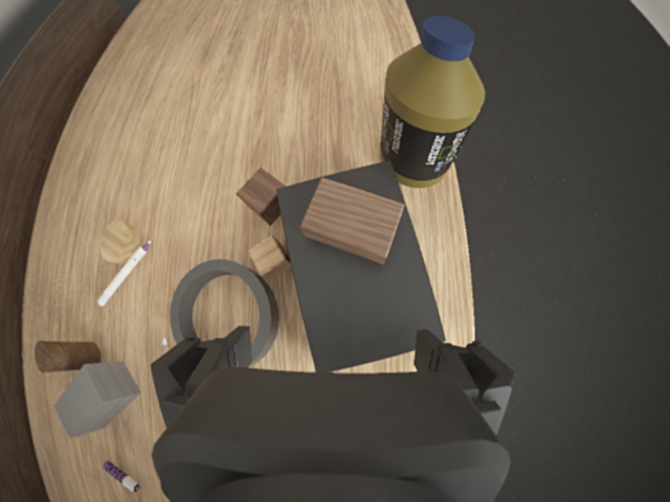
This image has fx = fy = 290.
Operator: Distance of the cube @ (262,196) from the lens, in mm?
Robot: Around 233 mm.
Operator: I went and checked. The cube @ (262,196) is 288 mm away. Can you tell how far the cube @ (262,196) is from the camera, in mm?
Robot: 288 mm.
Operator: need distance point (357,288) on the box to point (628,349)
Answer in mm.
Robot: Around 1843 mm.
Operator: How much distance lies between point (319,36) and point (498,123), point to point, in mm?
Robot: Around 1364 mm.
